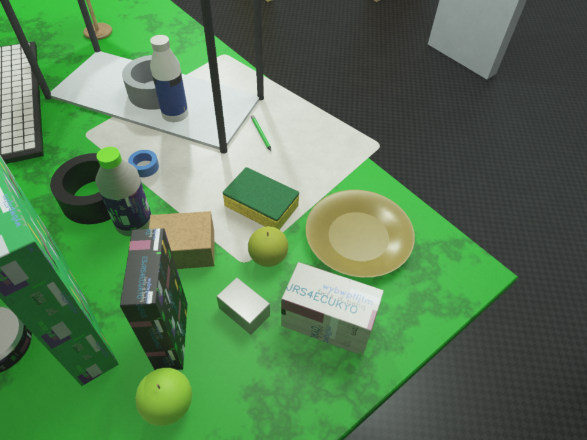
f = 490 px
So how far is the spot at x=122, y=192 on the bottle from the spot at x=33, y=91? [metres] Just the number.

0.434

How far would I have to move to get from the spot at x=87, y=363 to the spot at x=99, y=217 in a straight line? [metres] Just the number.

0.256

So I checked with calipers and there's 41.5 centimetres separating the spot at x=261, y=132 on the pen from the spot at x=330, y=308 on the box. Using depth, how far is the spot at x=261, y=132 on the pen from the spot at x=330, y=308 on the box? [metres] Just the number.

0.415

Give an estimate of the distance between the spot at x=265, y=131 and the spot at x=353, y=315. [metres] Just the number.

0.443

